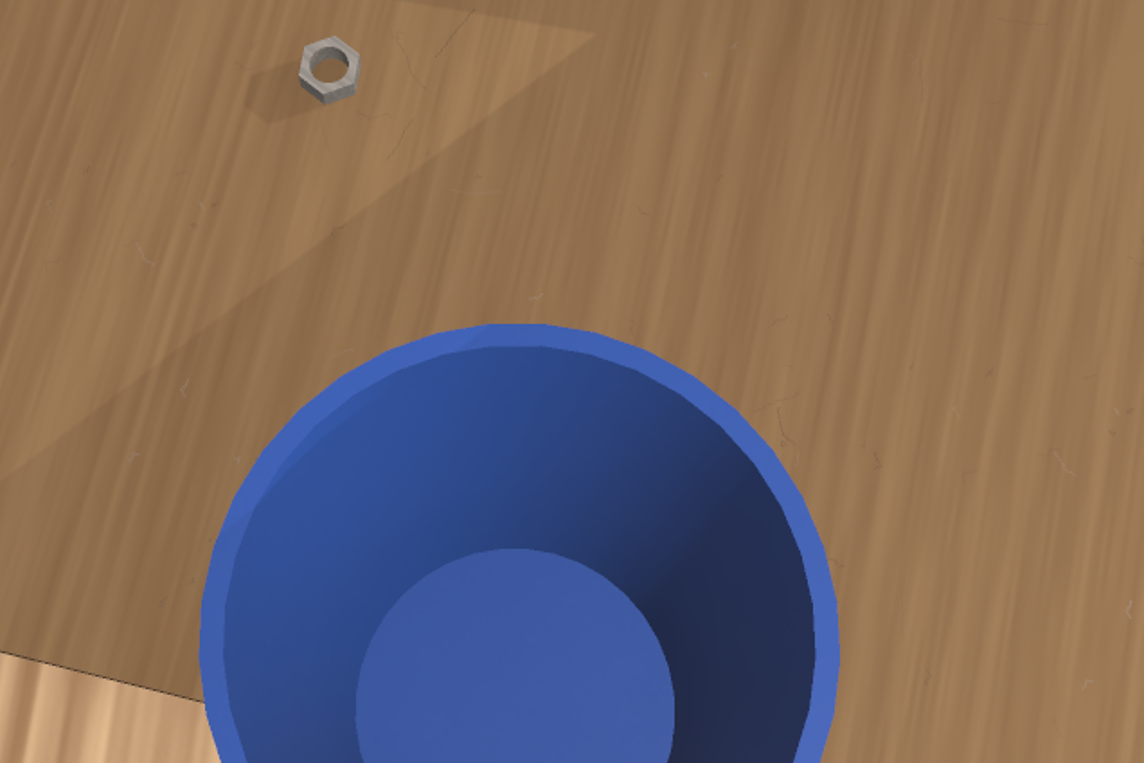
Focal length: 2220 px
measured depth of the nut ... 15.2 in.
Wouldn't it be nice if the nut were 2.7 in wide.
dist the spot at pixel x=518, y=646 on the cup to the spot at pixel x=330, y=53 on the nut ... 4.2 in.
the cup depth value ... 13.6 in.
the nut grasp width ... 0.4 in.
